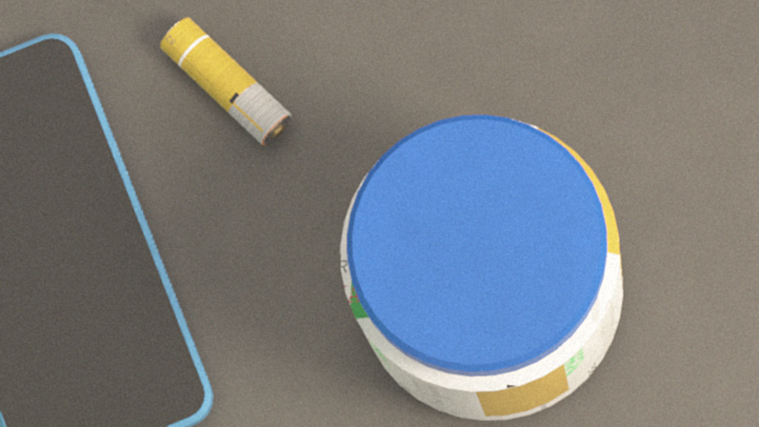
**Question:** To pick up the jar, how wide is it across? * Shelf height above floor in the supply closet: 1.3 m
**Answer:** 0.088 m

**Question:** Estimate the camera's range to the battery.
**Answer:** 1.214 m

